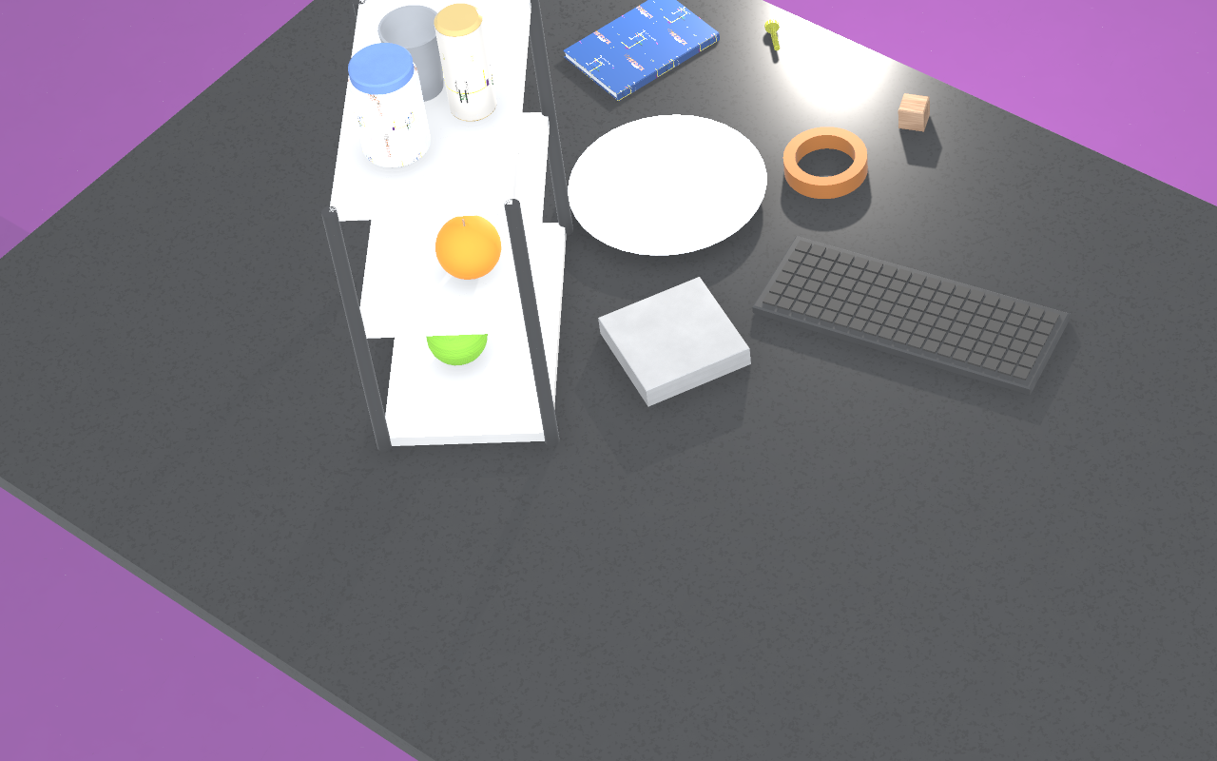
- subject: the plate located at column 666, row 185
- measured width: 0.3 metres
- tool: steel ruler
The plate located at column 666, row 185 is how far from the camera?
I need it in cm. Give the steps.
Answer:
Real span = 30.0 cm (given)
Opposite edges: (569, 185), (765, 185)
Span in pixels = 765 - 569 = 196 px
Focal length ≈ 2930 px
Distance = focal length · real span / span in pixels = 2930 · 30.0 / 196 = 448.5 cm
